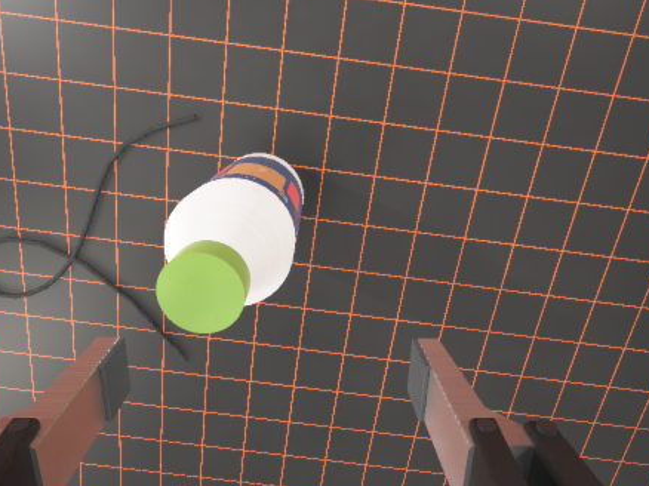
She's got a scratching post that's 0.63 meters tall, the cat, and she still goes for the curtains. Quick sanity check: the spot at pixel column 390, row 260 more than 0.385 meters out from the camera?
No
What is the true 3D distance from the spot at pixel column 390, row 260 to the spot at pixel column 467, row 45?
0.143 meters
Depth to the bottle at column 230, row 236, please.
0.159 meters
